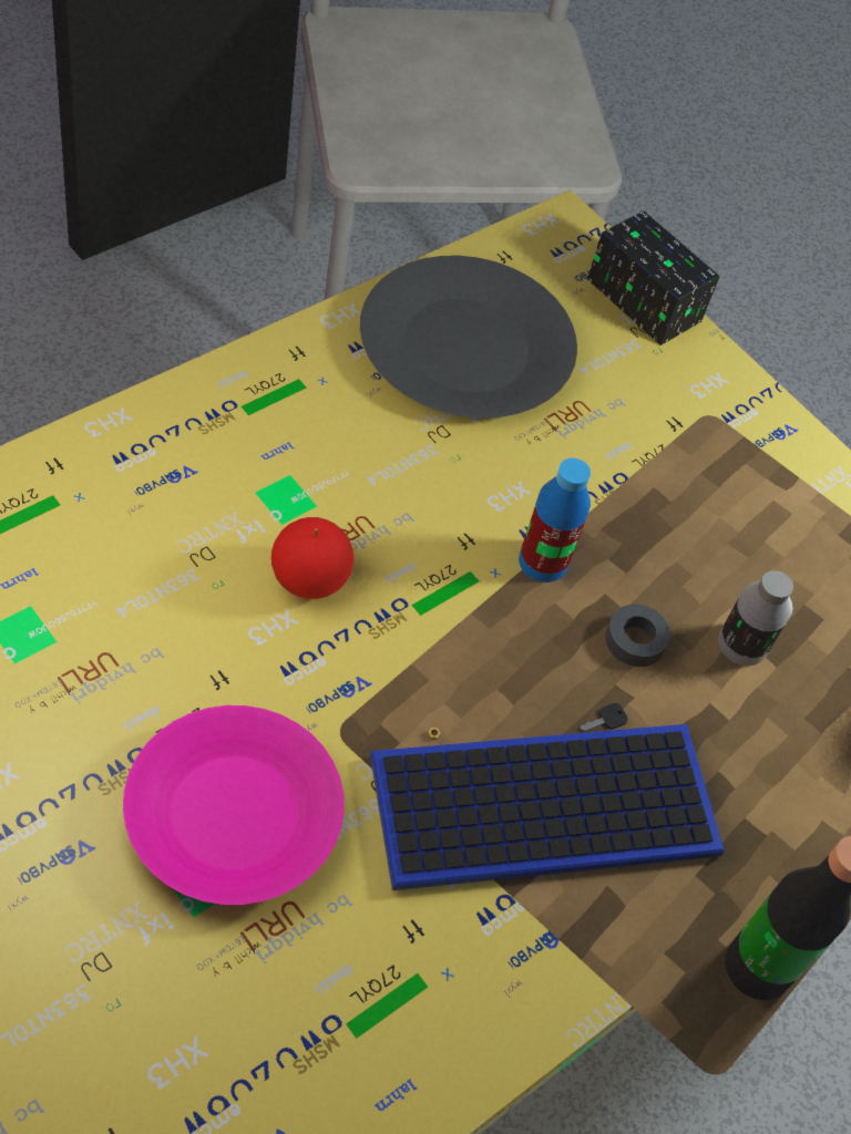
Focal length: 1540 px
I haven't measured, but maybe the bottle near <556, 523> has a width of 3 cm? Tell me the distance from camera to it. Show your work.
Actual size ≈ 4.9 cm
Edges: (533, 511), (582, 527)
Size in pixels = √((582 − 533)² + (527 − 511)²) = 52 px
Depth = focal length × actual size / size in pixels = 1540 × 4.9 / 52 = 145.1 cm
